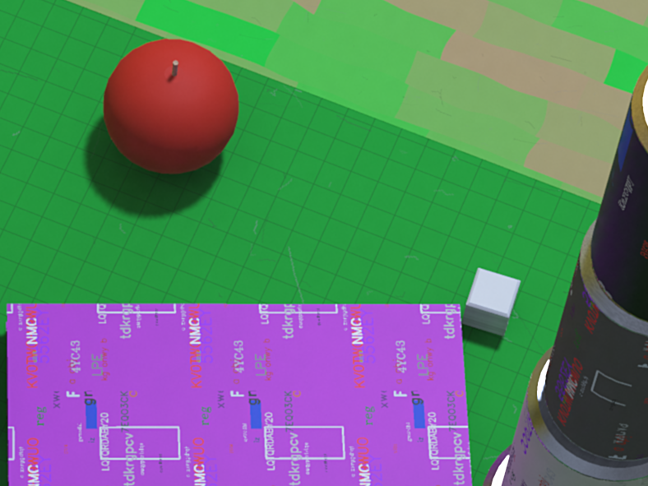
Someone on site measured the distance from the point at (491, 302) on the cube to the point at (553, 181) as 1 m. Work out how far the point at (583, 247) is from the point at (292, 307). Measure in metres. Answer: Straight-line distance, the point at (583, 247) to the point at (292, 307): 0.3 m.
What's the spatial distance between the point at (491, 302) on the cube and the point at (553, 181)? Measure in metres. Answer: A string stretched from the point at (491, 302) on the cube to the point at (553, 181) would measure 1 m.
